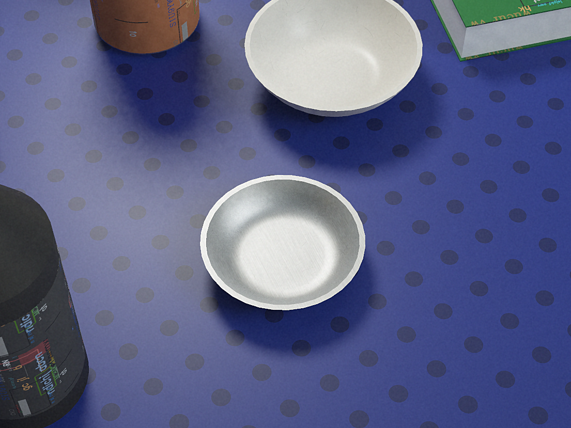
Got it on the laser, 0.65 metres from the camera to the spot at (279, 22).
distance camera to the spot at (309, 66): 0.649 metres.
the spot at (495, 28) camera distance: 0.644 metres.
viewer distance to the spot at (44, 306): 0.464 metres.
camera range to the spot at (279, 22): 0.65 metres.
